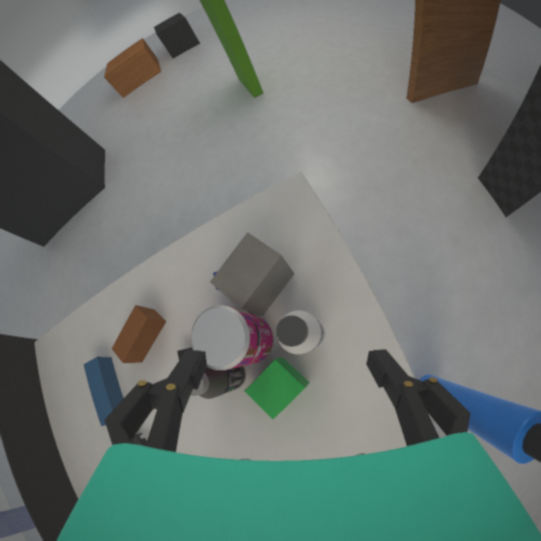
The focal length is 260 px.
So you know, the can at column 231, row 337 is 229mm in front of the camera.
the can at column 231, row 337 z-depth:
229mm.
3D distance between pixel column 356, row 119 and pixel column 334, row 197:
410mm.
